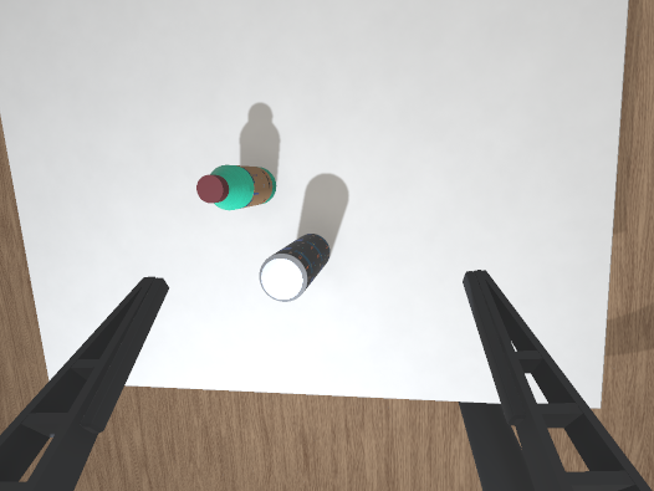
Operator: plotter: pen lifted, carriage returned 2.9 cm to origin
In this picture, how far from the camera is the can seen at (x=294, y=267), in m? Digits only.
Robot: 0.356
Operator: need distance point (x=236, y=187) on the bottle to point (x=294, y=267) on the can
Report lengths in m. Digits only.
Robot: 0.114
